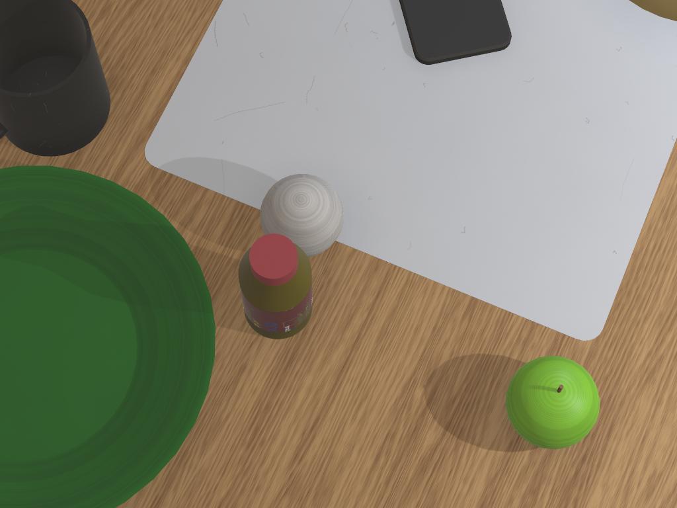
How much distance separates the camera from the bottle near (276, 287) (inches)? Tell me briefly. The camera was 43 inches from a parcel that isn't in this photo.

About 35.3 inches.

